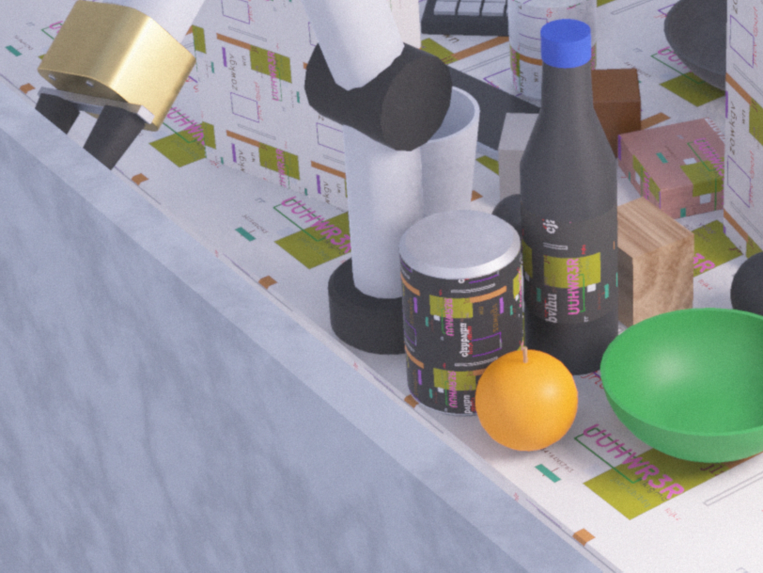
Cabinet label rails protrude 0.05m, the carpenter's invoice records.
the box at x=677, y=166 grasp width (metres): 0.07
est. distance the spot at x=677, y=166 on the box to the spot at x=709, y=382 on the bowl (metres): 0.23
